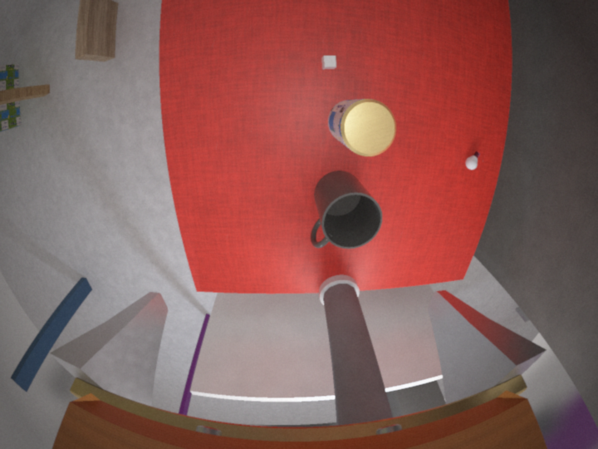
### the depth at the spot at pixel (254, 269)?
The depth of the spot at pixel (254, 269) is 50.5 cm.

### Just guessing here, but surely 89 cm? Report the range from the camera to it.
The distance between the lens and the spot at pixel (254, 269) is 50.5 cm.

